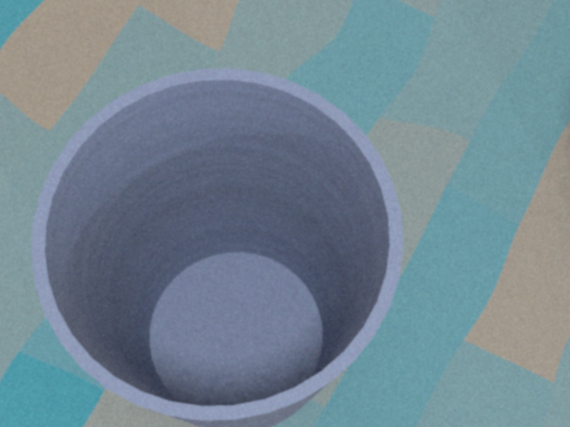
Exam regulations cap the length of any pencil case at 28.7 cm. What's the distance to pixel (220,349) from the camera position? 33.4 cm.
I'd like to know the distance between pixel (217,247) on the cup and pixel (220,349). 3.1 cm.
